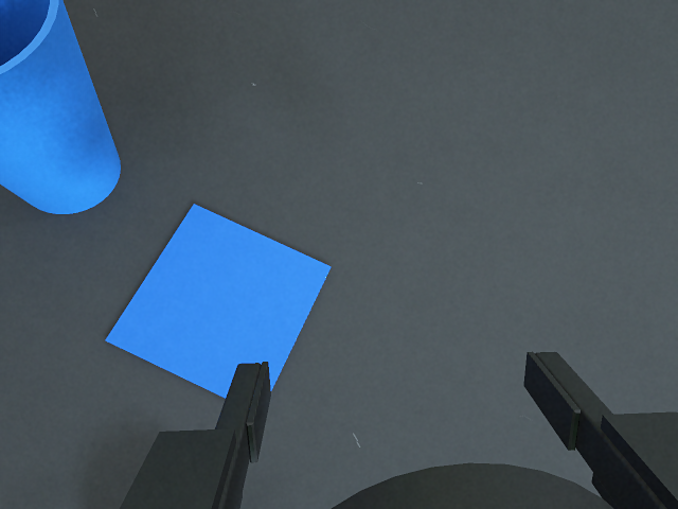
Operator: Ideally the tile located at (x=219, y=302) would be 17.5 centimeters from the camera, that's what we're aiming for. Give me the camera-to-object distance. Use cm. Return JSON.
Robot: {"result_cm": 24.3}
